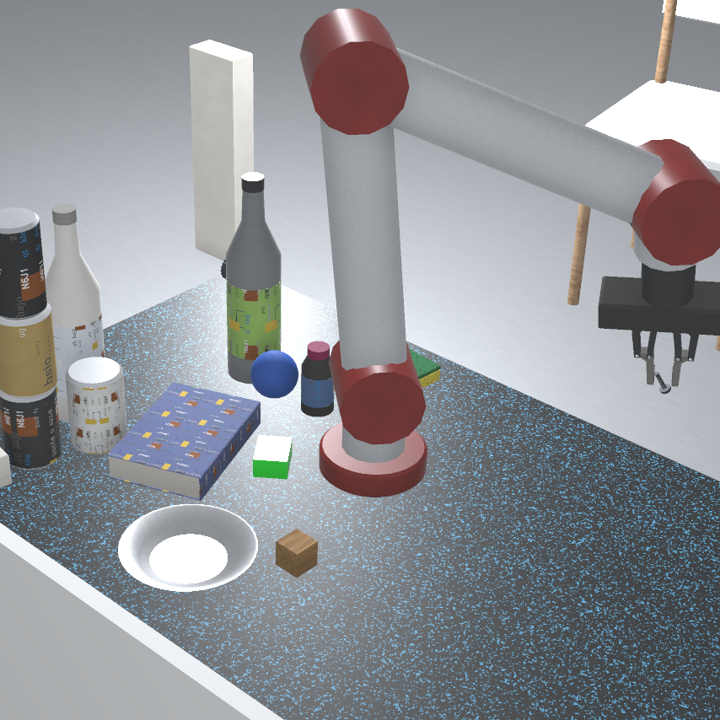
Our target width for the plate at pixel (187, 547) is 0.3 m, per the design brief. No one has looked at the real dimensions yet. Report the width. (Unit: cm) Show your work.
Distance from the camera: about 165.9 cm
Endpoints: (118, 547), (257, 547)
Apparent size = 257 - 118 = 139 px
Focal length: about 1420 px
Actual size = distance from the camera * apparent size / focal length = 165.9 * 139 / 1420 = 16.2 cm
